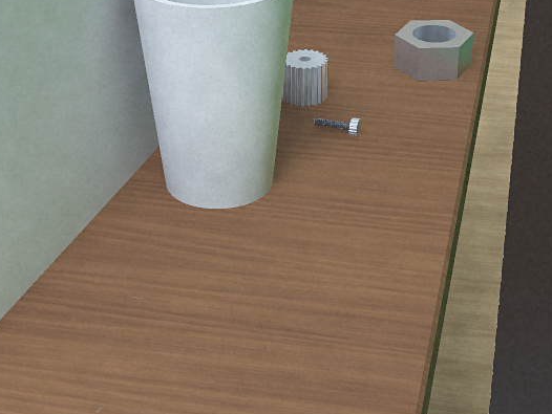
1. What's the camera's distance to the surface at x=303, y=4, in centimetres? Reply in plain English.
The camera is 86.6 cm from the surface at x=303, y=4.
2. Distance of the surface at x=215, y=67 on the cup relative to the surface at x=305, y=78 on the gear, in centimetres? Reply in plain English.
Just about 13.9 cm.
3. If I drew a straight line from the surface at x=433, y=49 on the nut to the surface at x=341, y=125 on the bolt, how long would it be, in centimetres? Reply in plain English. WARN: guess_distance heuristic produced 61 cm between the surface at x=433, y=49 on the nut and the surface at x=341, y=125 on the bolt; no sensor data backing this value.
About 8.4 cm, straight-line.
